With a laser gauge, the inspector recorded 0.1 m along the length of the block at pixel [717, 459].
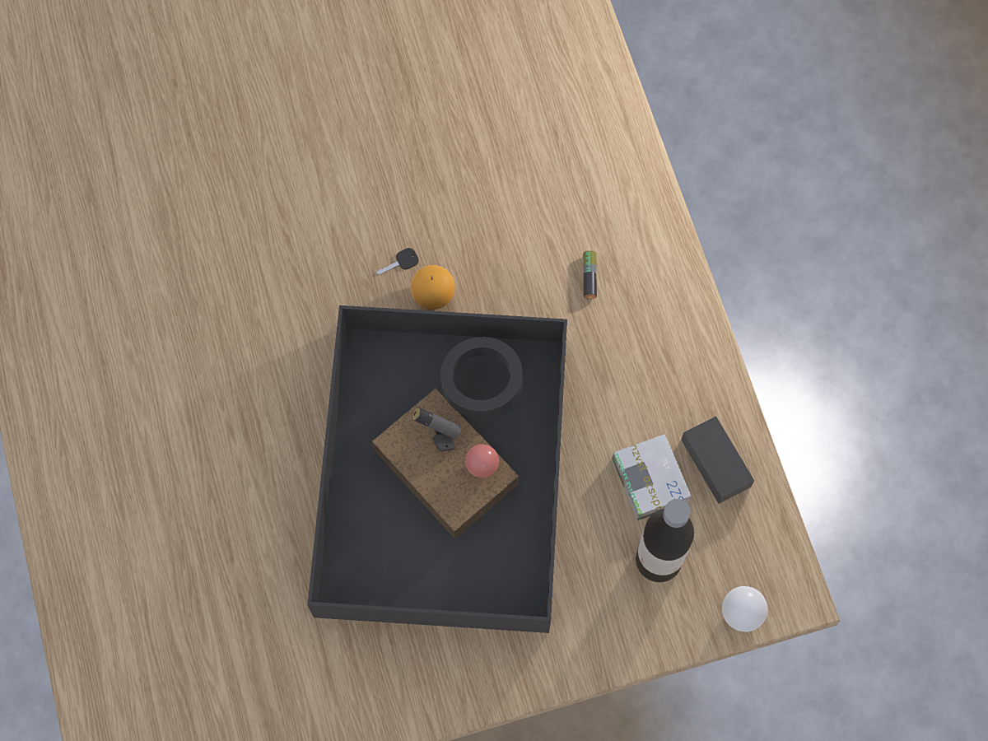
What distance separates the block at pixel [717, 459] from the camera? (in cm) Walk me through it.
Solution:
Real span = 10.0 cm, as given
Opposite edges: (697, 426), (737, 494)
Span in pixels = sqrt((737 - 697)**2 + (494 - 426)**2) = 79 px
Focal length ~ 1660 px
Depth = focal length * real span / span in pixels = 1660 * 10.0 / 79 = 210.1 cm
